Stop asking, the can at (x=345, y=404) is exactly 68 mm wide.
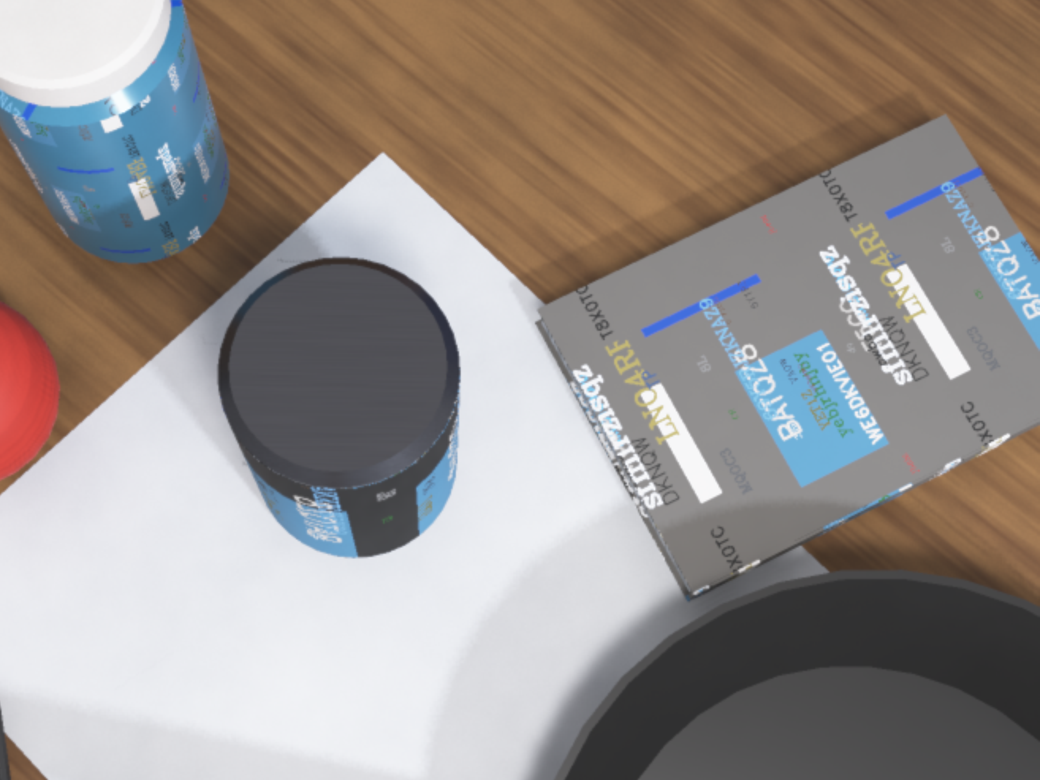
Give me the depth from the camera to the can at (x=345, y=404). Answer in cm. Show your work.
Real span: about 6.8 cm, as given
Opposite edges: (242, 453), (457, 357)
Span in the image = sqrt((457 - 242)^2 + (453 - 357)^2) = 235 px
Focal length: about 1550 px
Distance = focal length * real span / span in the image = 1550 * 6.8 / 235 = 44.9 cm
